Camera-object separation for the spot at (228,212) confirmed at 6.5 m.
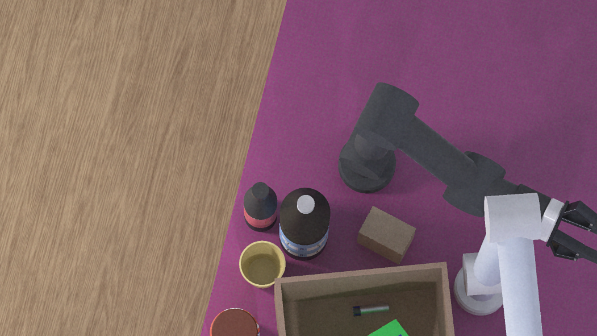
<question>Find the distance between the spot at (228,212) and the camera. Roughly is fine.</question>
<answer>6.5 m</answer>
